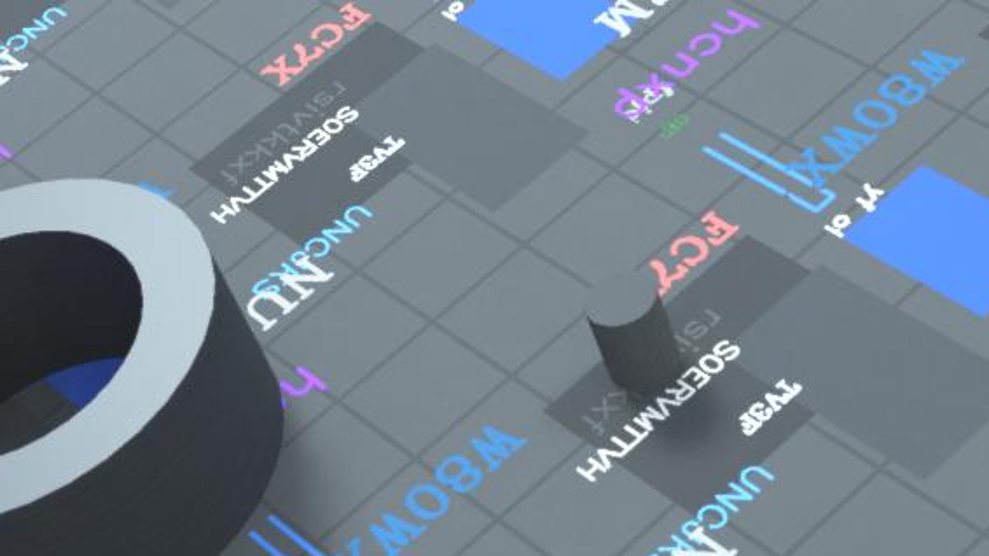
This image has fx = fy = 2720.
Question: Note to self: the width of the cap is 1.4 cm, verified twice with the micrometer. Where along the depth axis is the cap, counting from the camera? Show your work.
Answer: True span = 1.4 cm (from the question)
Edge pixels: (598, 344), (667, 318)
Apparent span = sqrt((667 - 598)^2 + (344 - 318)^2) = 74 px
Distance = focal length * true span / apparent span = 2720 * 1.4 / 74 = 51.5 cm
